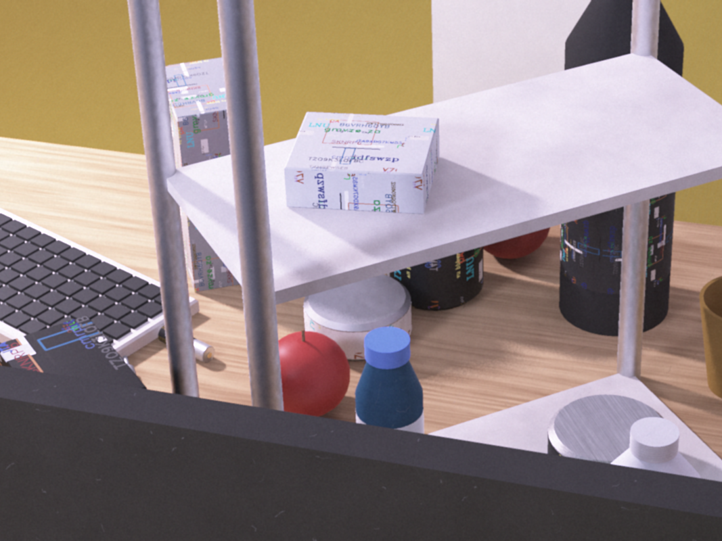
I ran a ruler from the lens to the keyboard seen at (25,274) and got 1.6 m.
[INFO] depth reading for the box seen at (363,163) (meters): 1.134
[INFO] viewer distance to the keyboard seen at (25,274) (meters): 1.6
